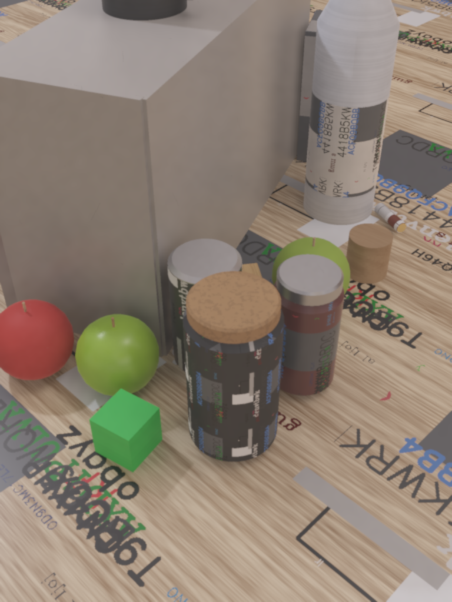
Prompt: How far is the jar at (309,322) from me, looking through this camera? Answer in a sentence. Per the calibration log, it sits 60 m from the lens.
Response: 60 m can't be right. It looks like about 60.5 centimeters.

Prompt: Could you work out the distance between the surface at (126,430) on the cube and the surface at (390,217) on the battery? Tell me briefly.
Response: 45.6 centimeters

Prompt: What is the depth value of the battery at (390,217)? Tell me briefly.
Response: 87.9 centimeters, roughly.

